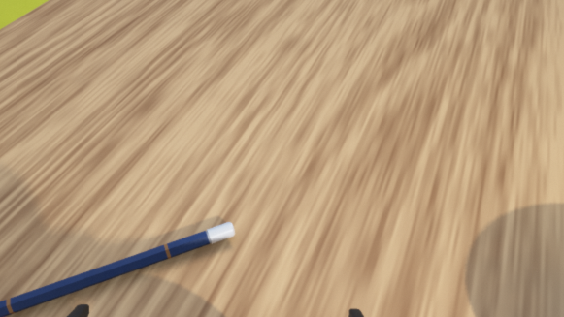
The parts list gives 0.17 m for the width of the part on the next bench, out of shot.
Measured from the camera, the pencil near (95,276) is 0.24 m away.
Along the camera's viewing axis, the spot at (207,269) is 0.25 m out.
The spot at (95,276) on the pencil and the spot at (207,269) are 0.05 m apart.
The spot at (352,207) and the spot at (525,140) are 0.12 m apart.
